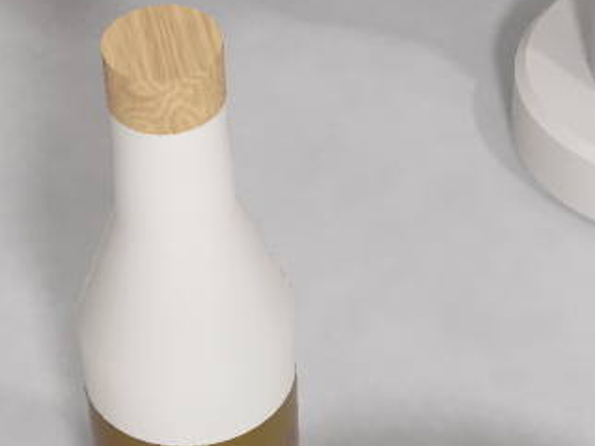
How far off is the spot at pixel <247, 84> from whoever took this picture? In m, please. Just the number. 0.874
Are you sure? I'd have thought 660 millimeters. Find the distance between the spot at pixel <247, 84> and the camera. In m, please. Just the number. 0.874
